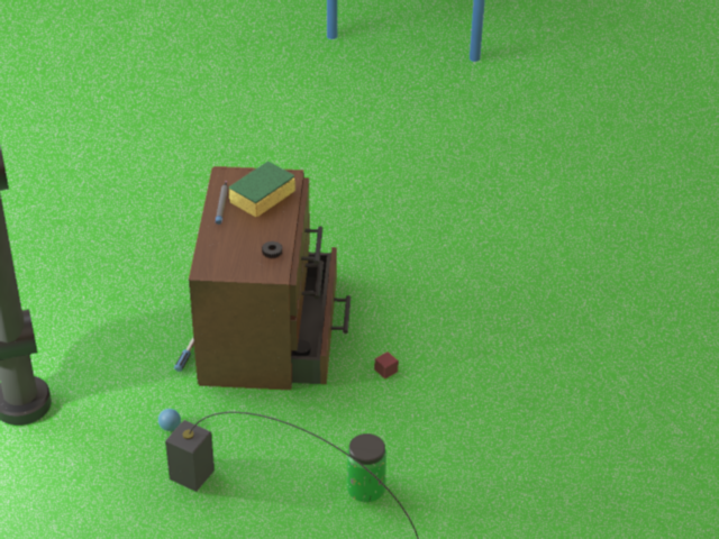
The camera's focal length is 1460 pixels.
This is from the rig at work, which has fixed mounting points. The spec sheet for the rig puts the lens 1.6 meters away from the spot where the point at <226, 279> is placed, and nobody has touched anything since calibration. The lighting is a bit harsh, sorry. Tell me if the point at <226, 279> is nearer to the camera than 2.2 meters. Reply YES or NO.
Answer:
YES
